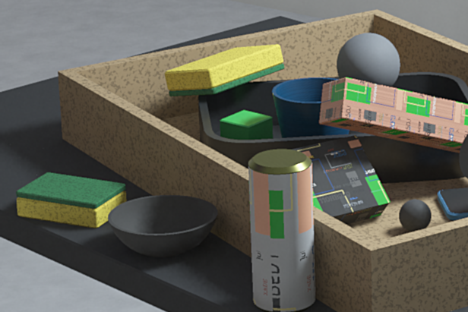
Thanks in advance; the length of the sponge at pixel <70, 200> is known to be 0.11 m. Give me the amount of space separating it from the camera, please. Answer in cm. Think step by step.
Real span = 11.0 cm, as given
Opposite edges: (16, 192), (116, 207)
Span in pixels = √((116 - 16)² + (207 - 192)²) = 101 px
Focal length ≈ 2060 px
Depth = focal length × real span / span in pixels = 2060 × 11.0 / 101 = 224.4 cm
